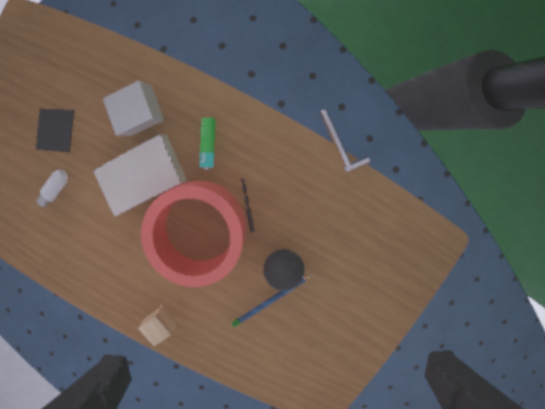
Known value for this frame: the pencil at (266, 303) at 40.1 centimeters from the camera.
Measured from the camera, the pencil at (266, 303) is 40.1 centimeters away.
